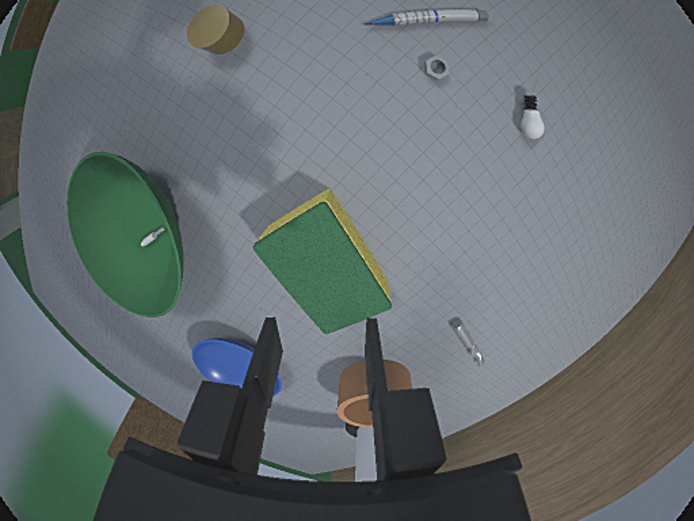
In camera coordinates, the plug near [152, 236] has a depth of 20.7 centimeters.
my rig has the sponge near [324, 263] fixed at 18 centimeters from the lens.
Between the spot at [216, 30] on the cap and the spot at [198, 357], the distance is 34.2 centimeters.
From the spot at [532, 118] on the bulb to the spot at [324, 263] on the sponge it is 18.9 centimeters.
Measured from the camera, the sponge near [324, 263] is 18 centimeters away.
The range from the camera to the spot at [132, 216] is 20.4 centimeters.
